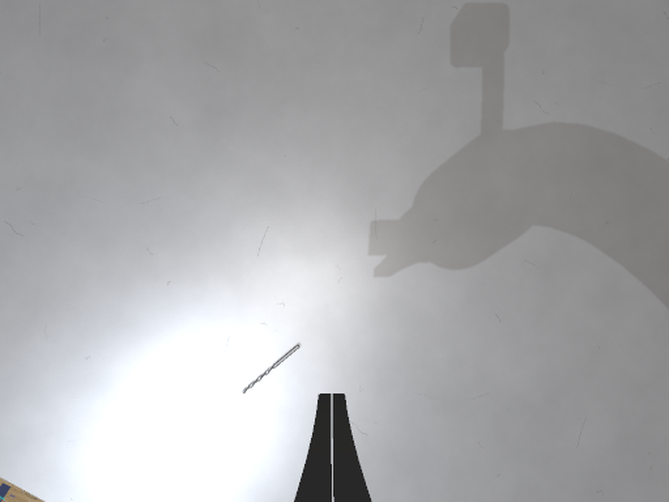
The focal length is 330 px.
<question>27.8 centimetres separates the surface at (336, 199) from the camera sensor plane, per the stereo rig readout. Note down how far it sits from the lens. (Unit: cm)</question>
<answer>27.8 cm.</answer>
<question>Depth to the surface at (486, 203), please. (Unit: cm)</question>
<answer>28.6 cm.</answer>
